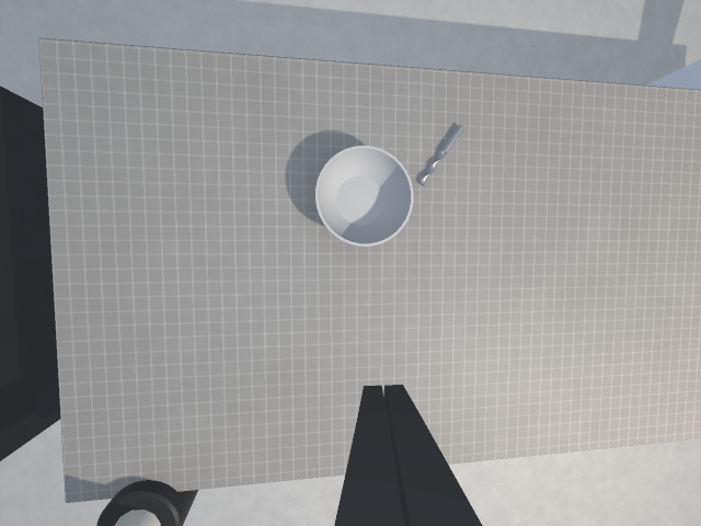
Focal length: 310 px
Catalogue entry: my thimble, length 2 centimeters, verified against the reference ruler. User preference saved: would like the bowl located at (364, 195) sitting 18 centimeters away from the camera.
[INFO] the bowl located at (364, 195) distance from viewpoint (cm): 39
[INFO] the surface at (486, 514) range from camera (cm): 130
